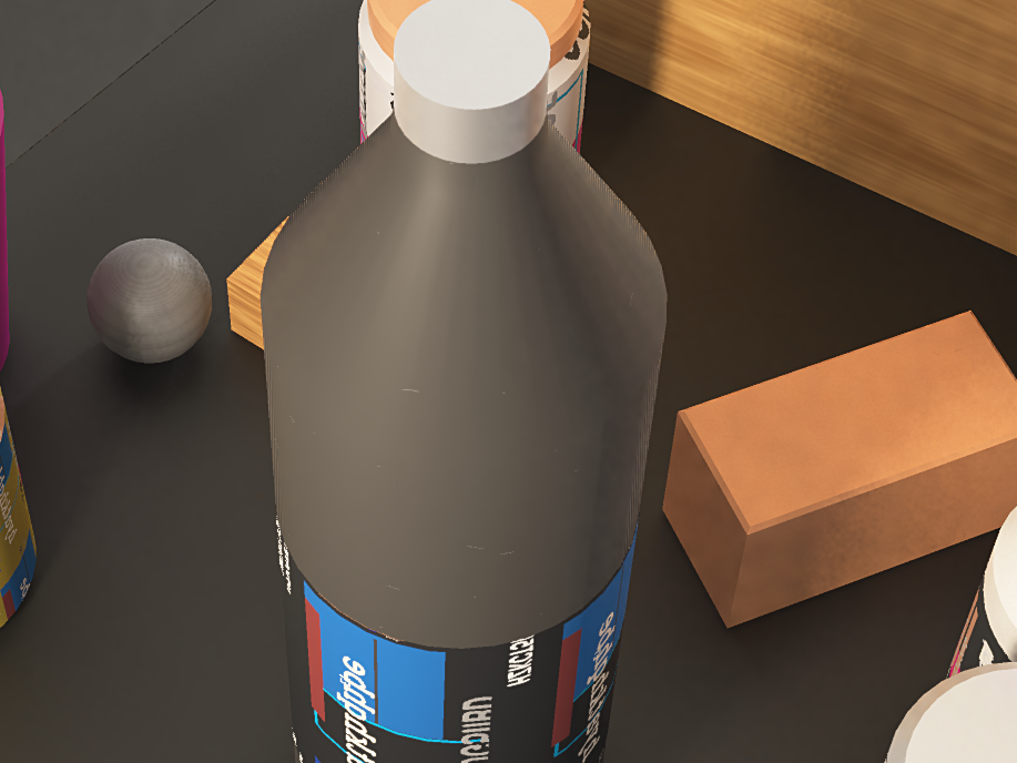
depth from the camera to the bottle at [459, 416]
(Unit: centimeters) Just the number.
51.8
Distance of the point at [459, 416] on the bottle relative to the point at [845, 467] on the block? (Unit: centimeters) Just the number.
24.4
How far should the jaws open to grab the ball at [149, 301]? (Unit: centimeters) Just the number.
3.9
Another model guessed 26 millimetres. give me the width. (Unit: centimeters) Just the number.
3.9
